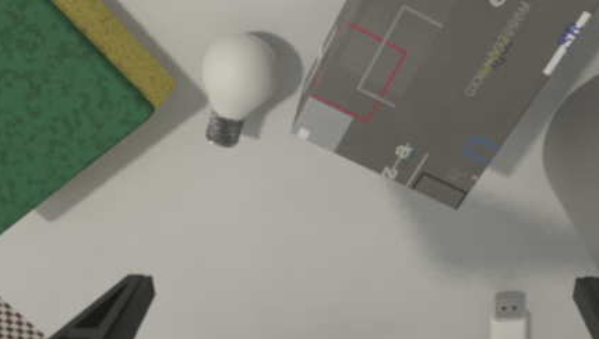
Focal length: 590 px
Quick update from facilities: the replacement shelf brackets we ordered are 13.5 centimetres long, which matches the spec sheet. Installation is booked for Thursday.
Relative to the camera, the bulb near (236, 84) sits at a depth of 22.1 centimetres.
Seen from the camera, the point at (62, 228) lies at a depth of 29.8 centimetres.
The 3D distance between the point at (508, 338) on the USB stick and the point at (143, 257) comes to 18.5 centimetres.
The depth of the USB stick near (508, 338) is 29.3 centimetres.
